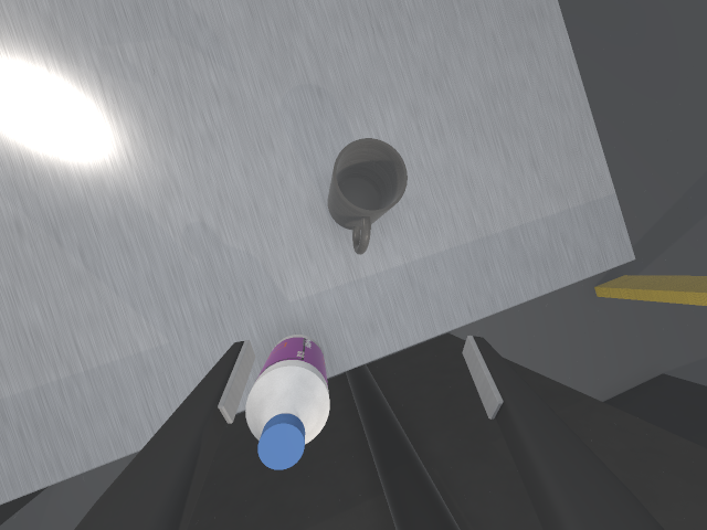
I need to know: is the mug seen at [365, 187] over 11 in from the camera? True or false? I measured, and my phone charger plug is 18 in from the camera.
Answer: True
